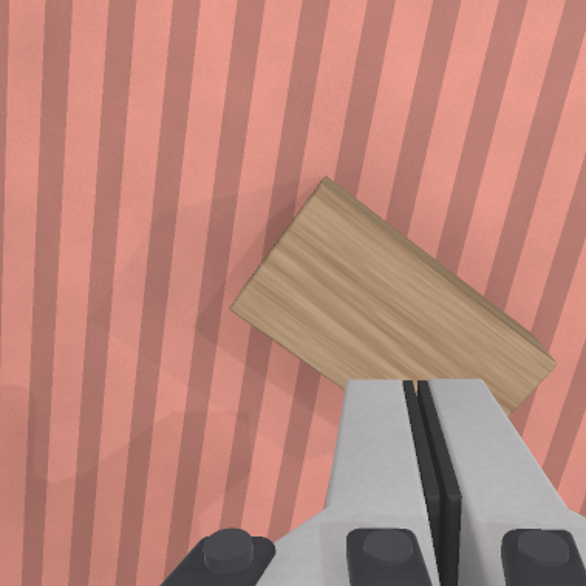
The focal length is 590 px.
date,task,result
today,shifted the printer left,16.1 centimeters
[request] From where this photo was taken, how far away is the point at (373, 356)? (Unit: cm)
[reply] 15.8 centimeters.
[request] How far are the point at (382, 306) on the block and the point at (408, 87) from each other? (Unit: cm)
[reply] 6.1 centimeters.
